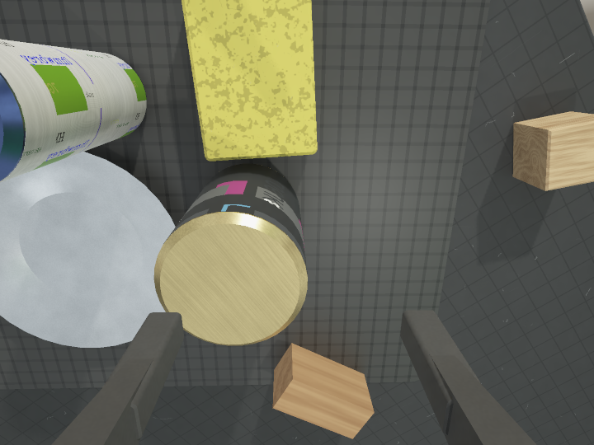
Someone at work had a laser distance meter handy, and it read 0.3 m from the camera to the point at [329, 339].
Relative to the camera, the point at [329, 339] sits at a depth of 0.3 m.
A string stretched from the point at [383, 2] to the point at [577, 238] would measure 0.216 m.
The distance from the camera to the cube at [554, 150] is 0.214 m.
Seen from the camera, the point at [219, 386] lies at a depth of 0.315 m.
